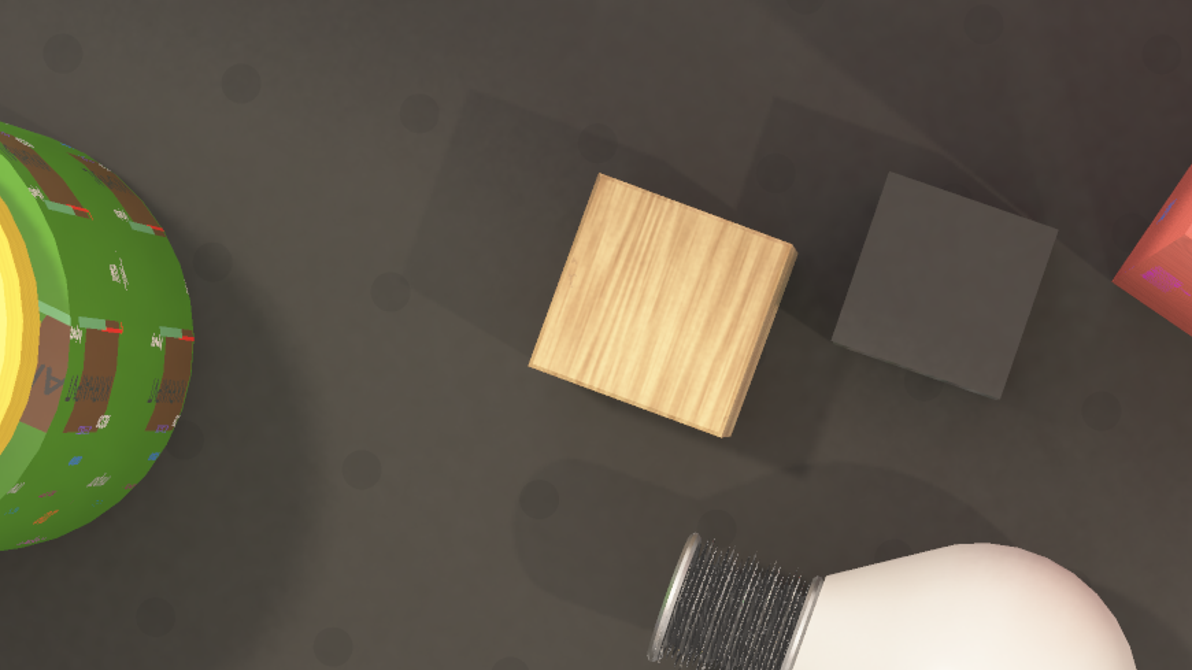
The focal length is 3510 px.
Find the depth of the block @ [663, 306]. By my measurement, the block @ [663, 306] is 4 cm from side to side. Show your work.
Real span: about 4.0 cm (from the question)
Opposite edges: (563, 269), (763, 343)
Span in the image = sqrt((763 - 563)^2 + (343 - 269)^2) = 213 px
Depth = focal length * real span / span in the image = 3510 * 4.0 / 213 = 65.9 cm
